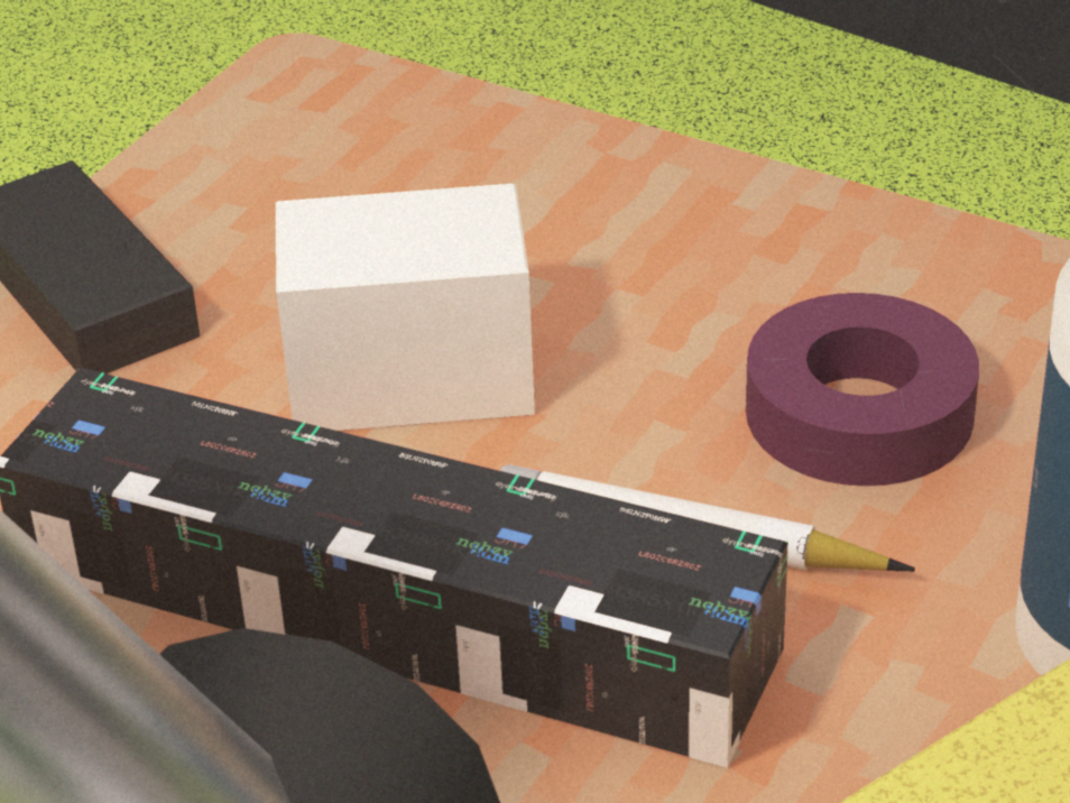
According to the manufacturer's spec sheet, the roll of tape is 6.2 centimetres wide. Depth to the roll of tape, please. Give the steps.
Physical size ≈ 6.2 cm (as stated)
Endpoints: (746, 389), (977, 389)
Size in pixels = 977 - 746 = 231 px
Focal length ≈ 2450 px
Depth = focal length × physical size / size in pixels = 2450 × 6.2 / 231 = 65.8 cm
